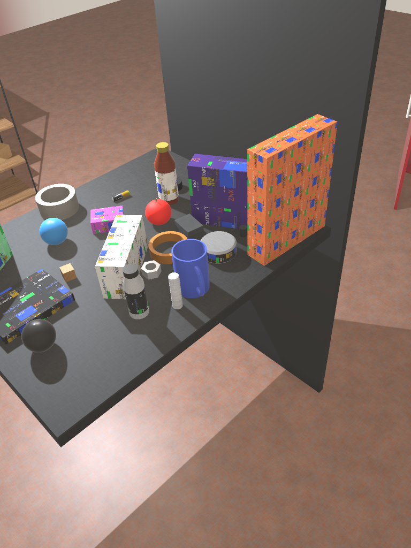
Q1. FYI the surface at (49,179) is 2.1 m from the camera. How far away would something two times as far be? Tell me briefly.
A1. That would be 4.2 m.

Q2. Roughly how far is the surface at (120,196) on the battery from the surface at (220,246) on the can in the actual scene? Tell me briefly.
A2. I get 0.27 m.

